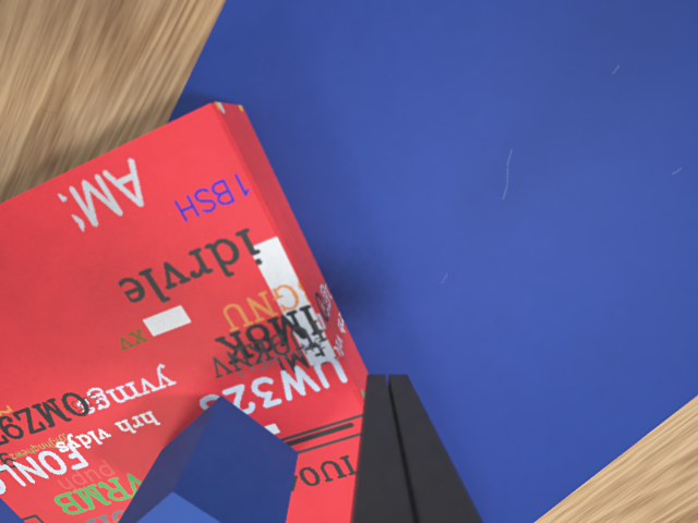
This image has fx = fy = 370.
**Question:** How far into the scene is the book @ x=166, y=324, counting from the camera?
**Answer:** 0.122 meters

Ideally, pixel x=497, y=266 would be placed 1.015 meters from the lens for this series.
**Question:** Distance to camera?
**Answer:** 0.14 meters

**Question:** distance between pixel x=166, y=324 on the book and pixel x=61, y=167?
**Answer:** 0.068 meters

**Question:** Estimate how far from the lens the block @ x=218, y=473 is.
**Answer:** 0.111 meters

